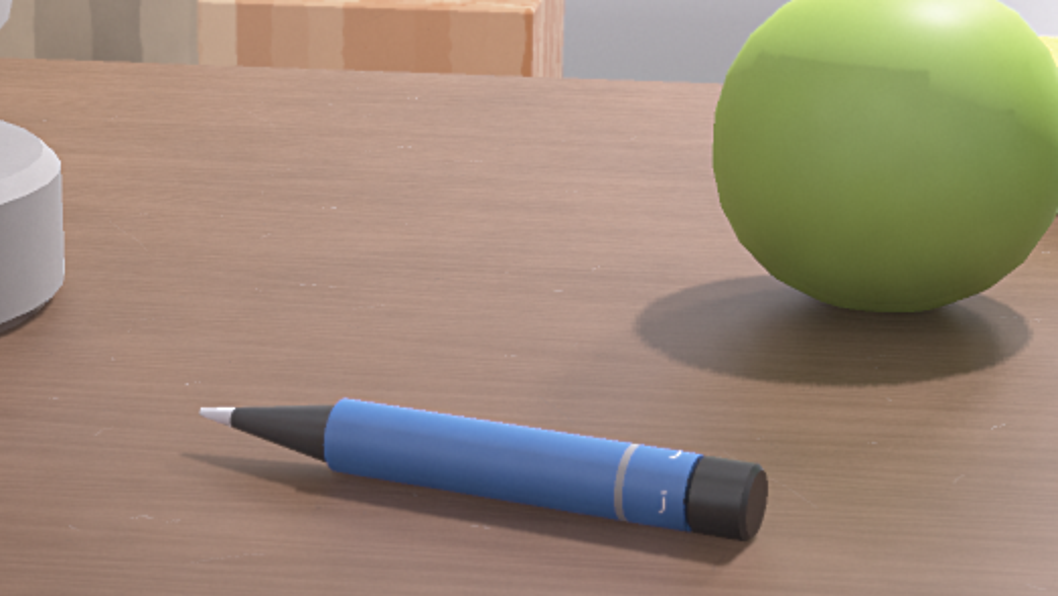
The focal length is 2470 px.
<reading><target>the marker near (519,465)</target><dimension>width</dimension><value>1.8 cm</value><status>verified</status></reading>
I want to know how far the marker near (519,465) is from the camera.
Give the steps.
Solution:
True size = 1.8 cm (as stated)
Edge pixels: (476, 494), (488, 422)
Size in pixels = sqrt((488 - 476)**2 + (494 - 422)**2) = 73 px
Distance = focal length * true size / size in pixels = 2470 * 1.8 / 73 = 60.9 cm
